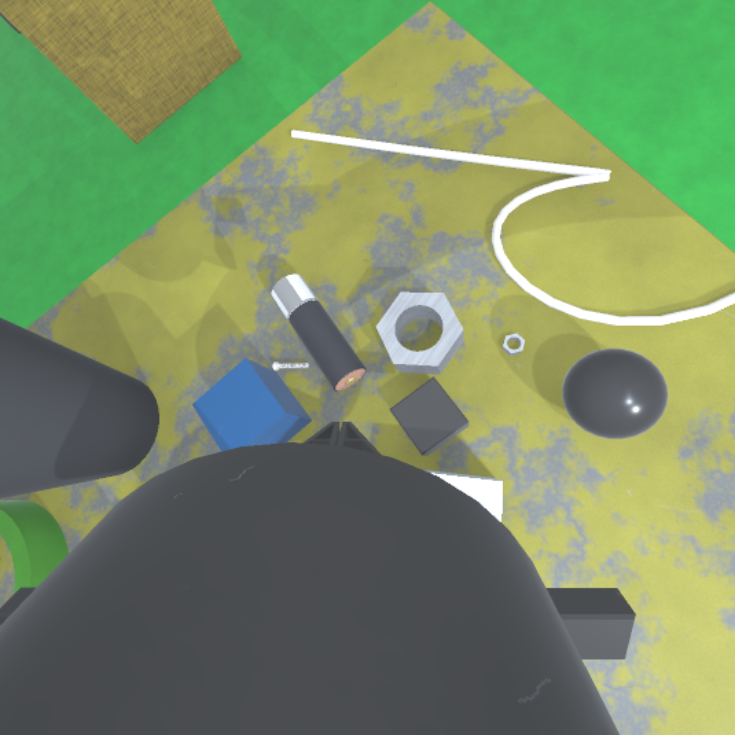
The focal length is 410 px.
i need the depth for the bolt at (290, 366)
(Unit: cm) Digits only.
24
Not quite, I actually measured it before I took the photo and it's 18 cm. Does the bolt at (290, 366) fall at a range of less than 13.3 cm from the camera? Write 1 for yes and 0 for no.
0
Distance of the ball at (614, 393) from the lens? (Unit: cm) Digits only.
12.5
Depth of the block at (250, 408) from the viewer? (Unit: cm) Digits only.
15.2
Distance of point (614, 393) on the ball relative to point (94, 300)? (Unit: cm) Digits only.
24.1
